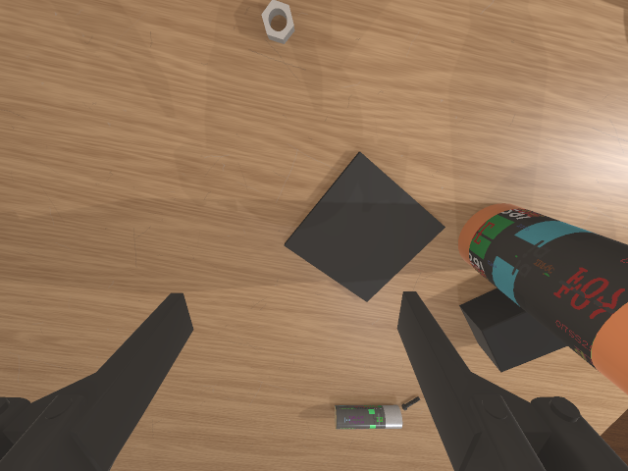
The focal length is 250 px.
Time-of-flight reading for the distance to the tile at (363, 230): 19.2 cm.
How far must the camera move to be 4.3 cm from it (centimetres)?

14.9 cm

